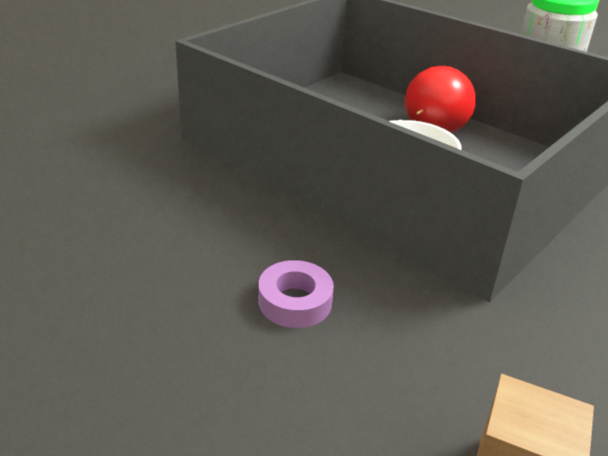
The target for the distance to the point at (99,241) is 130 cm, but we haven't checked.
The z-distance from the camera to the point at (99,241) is 59 cm.
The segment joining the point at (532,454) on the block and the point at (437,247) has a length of 23 cm.
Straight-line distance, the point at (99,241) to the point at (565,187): 42 cm.
